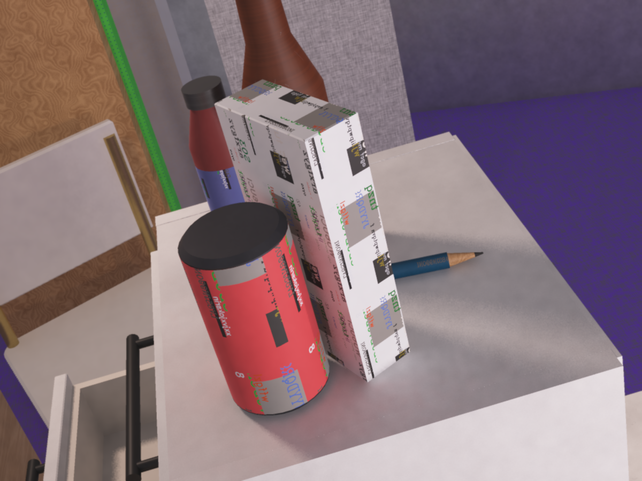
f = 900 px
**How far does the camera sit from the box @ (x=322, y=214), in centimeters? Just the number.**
49.9

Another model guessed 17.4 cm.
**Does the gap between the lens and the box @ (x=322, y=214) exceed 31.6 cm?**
yes

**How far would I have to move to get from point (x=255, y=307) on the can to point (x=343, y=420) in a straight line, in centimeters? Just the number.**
9.4

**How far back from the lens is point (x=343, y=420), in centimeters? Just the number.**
54.4

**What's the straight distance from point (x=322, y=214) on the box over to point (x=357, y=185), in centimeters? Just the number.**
2.7

